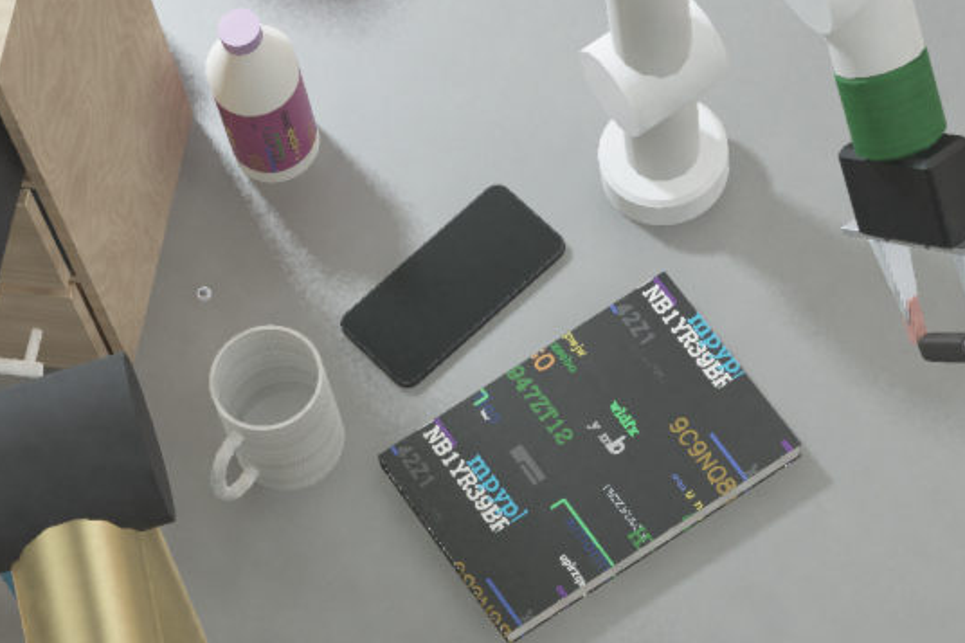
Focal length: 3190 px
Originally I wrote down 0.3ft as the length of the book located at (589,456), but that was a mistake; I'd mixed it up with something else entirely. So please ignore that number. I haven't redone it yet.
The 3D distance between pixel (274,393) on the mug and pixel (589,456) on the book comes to 0.8ft.
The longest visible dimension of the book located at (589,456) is 0.8ft.
